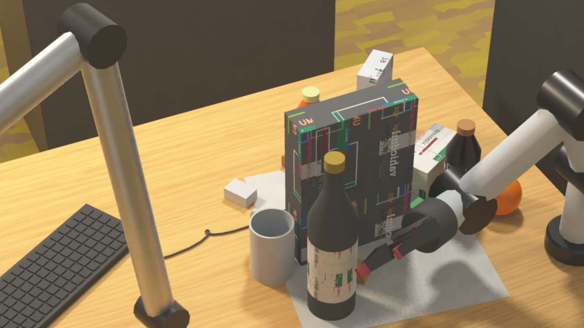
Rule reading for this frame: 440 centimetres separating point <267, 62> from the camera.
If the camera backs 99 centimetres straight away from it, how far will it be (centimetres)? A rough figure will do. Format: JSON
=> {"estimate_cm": 539}
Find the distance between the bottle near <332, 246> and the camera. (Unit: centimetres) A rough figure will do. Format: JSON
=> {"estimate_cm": 223}
